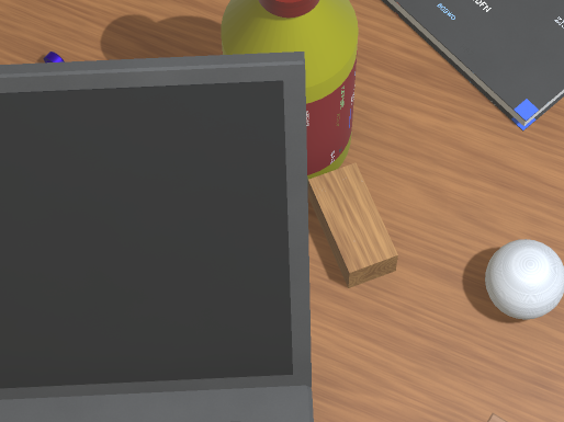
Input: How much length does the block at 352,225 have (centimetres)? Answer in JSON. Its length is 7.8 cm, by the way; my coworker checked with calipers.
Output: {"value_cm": 7.8}
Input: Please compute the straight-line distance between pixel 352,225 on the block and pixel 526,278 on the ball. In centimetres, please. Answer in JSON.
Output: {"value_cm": 12.2}
